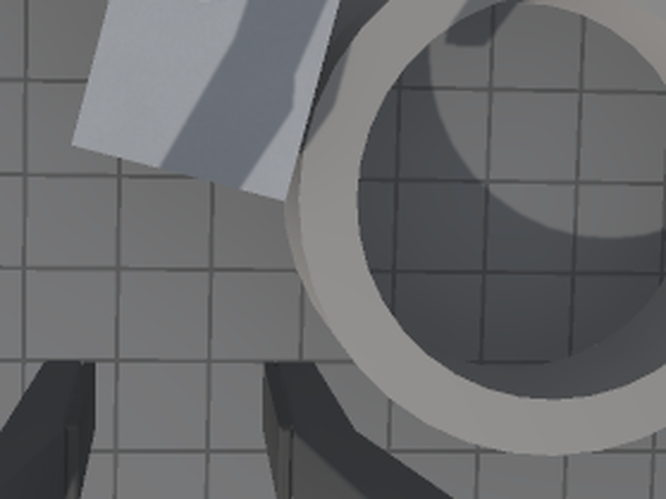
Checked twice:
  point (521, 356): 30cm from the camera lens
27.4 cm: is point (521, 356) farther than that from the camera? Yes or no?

Yes.

